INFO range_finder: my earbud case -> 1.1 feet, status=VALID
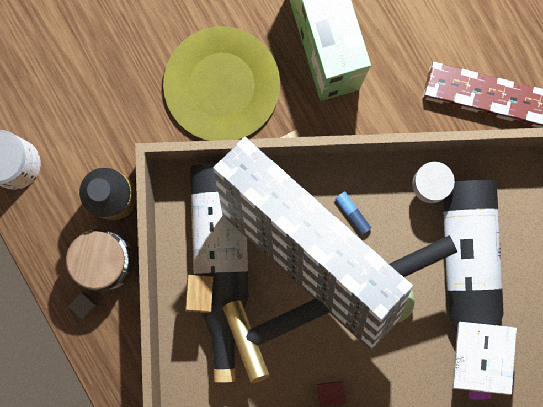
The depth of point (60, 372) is 8 feet.
